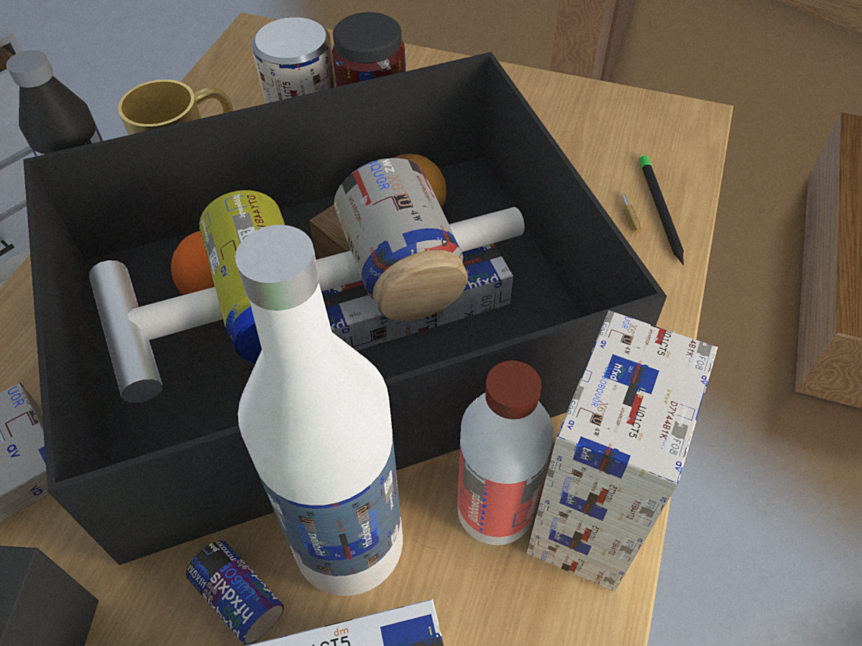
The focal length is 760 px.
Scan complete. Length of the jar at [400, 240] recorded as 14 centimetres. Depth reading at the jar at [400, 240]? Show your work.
Real span ≈ 14.0 cm (given)
Opposite edges: (365, 165), (433, 314)
Span in the image = √((433 − 365)² + (314 − 165)²) = 164 px
Distance from the camera = focal length × real span ÷ span in the image = 760 × 14.0 ÷ 164 = 64.9 cm
